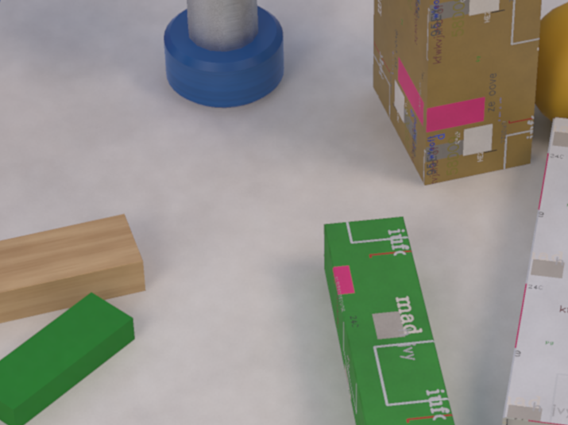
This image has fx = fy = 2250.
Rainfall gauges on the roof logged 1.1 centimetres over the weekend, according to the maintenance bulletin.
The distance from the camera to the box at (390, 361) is 116.8 centimetres.
